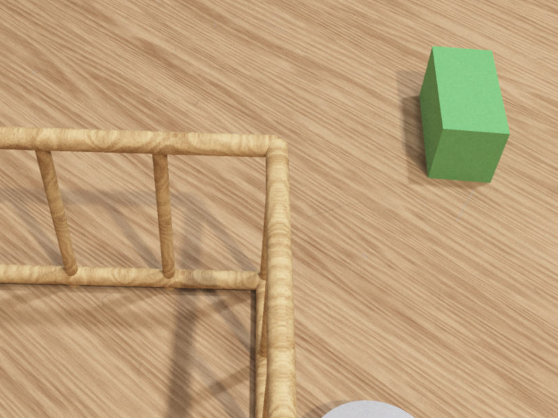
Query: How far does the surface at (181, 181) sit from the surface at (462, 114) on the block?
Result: 172 millimetres
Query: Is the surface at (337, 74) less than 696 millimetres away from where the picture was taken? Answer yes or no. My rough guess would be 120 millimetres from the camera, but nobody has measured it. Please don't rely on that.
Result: yes
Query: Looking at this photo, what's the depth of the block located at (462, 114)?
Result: 450 millimetres
